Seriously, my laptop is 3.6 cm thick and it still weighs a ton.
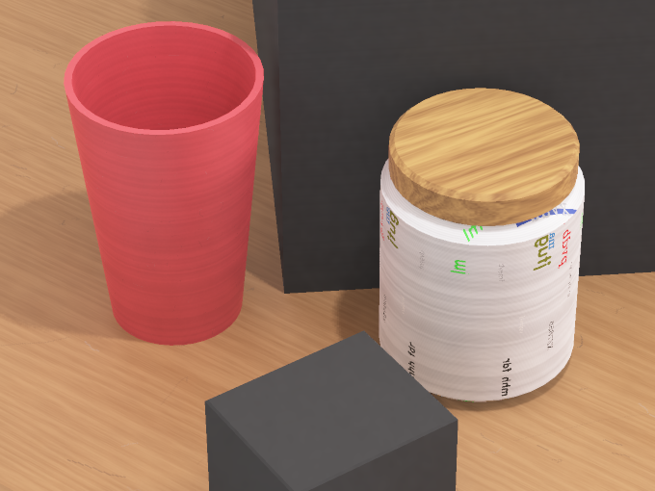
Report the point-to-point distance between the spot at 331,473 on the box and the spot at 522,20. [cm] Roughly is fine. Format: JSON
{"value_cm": 21}
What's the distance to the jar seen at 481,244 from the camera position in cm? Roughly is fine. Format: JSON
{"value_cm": 91}
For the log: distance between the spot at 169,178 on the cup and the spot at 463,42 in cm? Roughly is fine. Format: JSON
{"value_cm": 13}
